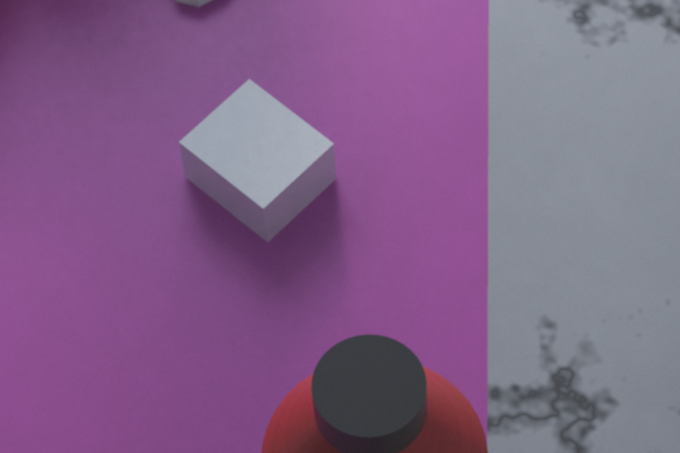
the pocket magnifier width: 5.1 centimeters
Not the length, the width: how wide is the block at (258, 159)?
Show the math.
Distance from the camera ~ 89.9 cm
Opposite edges: (206, 117), (311, 201)
Apparent span = sqrt((311 - 206)**2 + (201 - 117)**2) = 134 px
Focal length ~ 2740 px
Real span = distance from the camera * apparent span / focal length = 89.9 * 134 / 2740 = 4.4 cm
